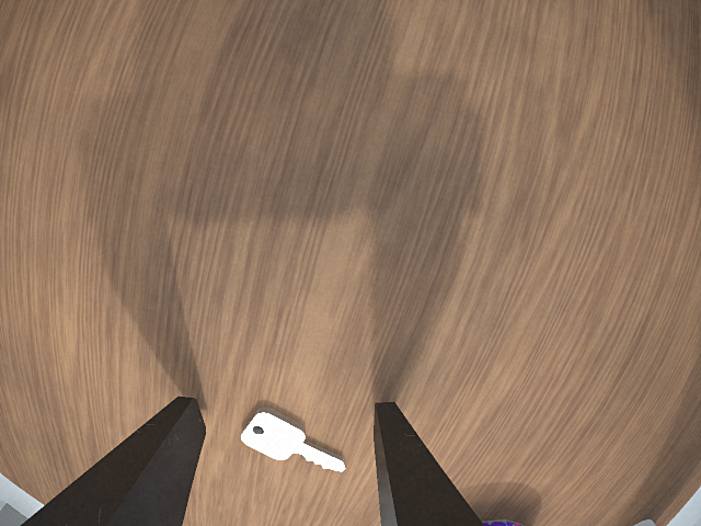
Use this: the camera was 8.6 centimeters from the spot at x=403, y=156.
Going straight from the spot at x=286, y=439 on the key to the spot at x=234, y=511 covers 6 centimeters.
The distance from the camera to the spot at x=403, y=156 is 8.6 centimeters.
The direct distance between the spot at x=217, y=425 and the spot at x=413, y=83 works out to 12.3 centimeters.
